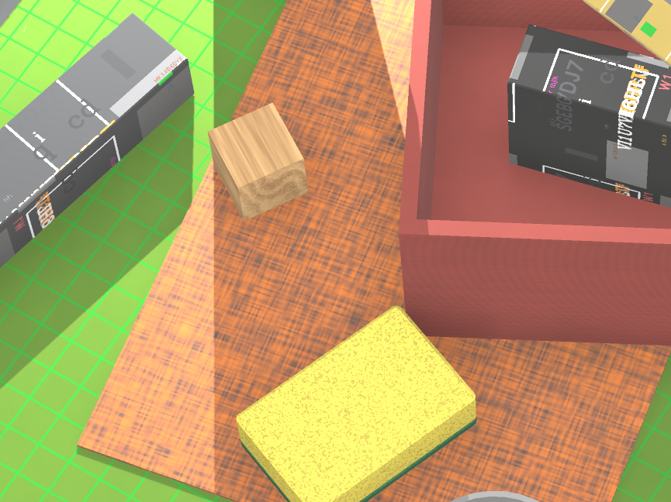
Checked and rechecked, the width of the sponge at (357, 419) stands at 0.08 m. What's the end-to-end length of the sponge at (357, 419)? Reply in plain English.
0.12 m.
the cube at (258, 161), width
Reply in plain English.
0.05 m wide.
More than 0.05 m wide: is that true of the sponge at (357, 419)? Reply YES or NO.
YES
